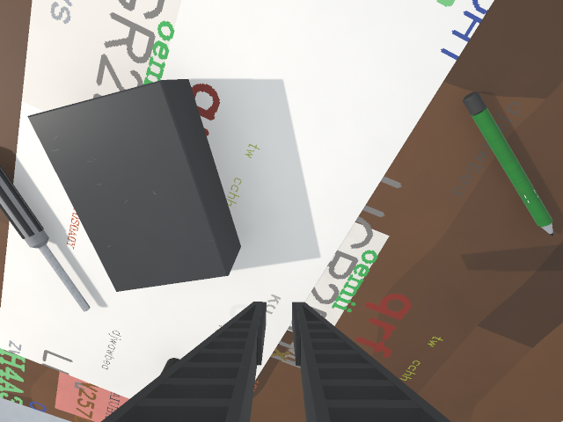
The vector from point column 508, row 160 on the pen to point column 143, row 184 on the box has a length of 19.6 cm.
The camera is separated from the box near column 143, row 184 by 16.9 cm.
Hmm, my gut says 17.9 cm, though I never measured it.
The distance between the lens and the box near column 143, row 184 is 16.9 cm.
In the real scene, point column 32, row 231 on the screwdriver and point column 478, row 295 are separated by 30.7 cm, point to point.
